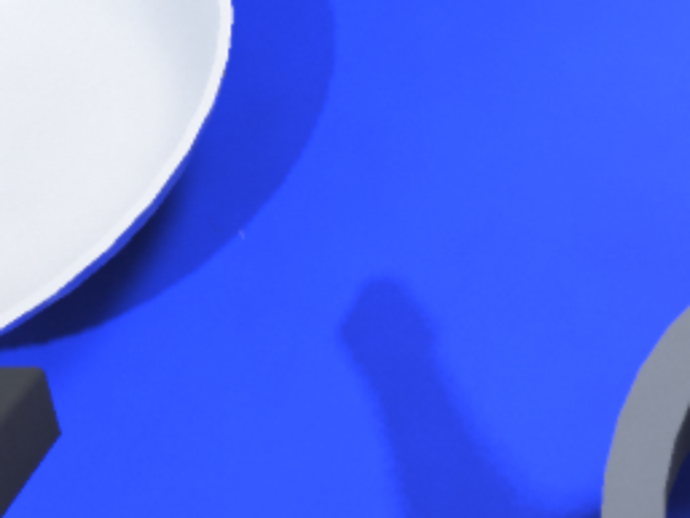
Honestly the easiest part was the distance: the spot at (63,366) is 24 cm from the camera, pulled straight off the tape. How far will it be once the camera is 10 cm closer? 14 cm
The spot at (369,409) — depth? 20.6 cm
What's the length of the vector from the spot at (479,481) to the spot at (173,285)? 10.2 cm
